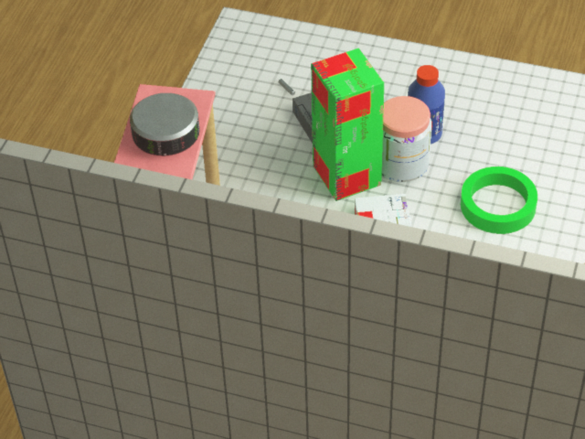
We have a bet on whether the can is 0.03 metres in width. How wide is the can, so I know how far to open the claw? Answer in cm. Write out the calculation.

Distance from the camera ≈ 178.9 cm
Endpoints: (131, 129), (198, 119)
Size in the image = √((198 - 131)² + (129 - 119)²) = 68 px
Focal length ≈ 1450 px
Actual size = distance from the camera × size in the image / focal length = 178.9 × 68 / 1450 = 8.4 cm
